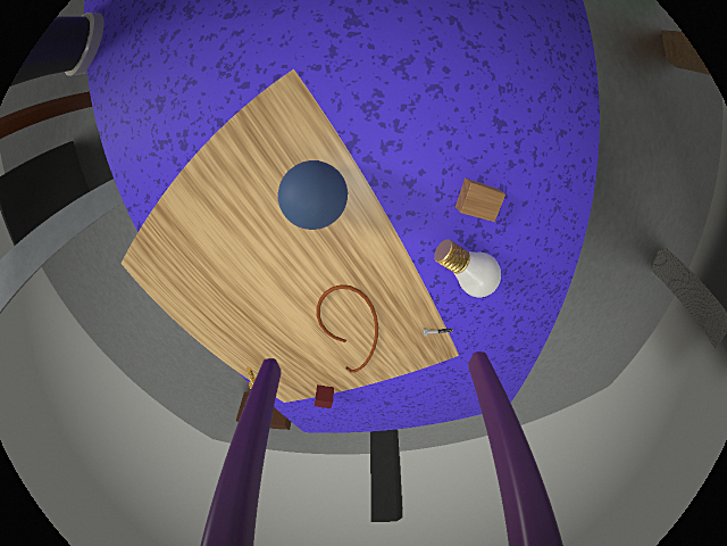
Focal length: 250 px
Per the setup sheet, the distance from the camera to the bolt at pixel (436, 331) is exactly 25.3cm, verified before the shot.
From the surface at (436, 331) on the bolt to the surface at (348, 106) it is 22.5cm.
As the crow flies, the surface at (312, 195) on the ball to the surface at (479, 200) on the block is 11.6cm.
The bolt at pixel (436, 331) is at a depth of 25.3cm.
